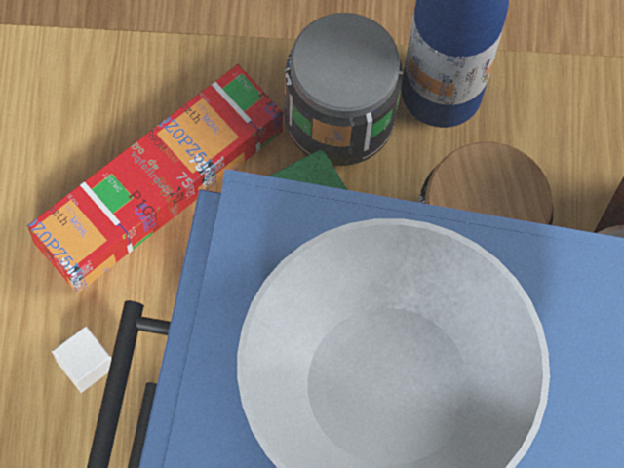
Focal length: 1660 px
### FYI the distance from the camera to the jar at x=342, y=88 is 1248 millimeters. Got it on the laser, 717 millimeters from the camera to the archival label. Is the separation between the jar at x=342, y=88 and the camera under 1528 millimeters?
yes

